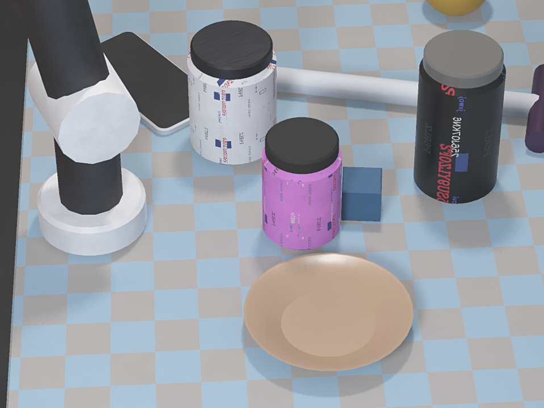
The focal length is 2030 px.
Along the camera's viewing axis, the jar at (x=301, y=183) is 1.81 metres out.
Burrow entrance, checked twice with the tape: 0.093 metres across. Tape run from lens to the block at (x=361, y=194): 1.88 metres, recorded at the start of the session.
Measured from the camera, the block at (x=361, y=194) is 1.88 metres away.
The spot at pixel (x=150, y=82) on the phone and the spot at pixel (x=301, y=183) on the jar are 0.3 metres apart.
